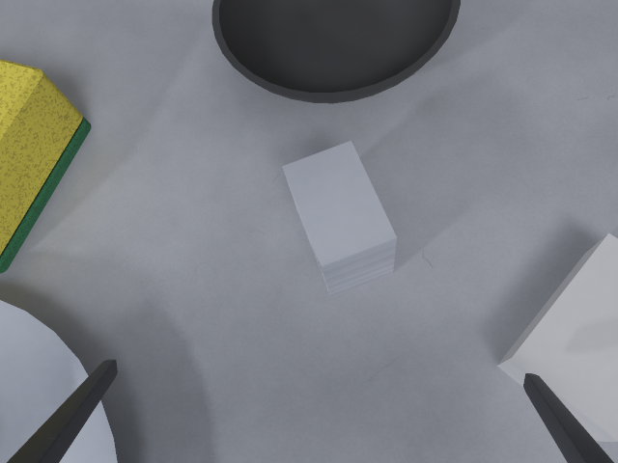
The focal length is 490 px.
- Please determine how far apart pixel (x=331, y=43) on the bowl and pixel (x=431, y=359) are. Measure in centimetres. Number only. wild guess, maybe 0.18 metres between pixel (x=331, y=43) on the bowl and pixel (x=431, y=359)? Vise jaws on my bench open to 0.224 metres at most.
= 13.6
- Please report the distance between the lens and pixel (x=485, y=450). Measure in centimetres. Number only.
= 15
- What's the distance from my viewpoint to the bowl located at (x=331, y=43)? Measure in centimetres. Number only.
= 21.2
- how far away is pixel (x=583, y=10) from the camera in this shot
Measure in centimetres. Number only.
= 20.8
